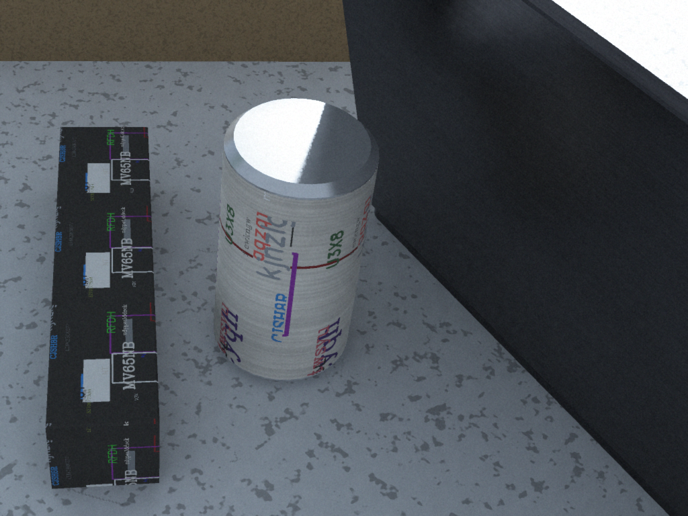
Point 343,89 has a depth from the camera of 71.4 centimeters.
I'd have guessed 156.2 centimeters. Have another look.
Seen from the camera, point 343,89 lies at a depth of 71.4 centimeters.
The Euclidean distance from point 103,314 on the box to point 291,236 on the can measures 9.5 centimeters.
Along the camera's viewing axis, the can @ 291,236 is 46.6 centimeters out.
